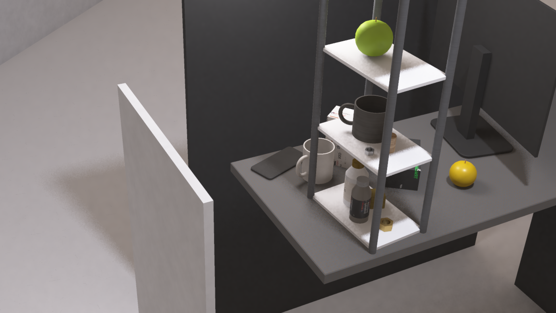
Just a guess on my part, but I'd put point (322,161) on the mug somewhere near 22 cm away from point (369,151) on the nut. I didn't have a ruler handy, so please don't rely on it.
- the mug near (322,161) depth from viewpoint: 190 cm
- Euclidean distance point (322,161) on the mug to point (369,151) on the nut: 26 cm
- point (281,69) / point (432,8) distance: 57 cm
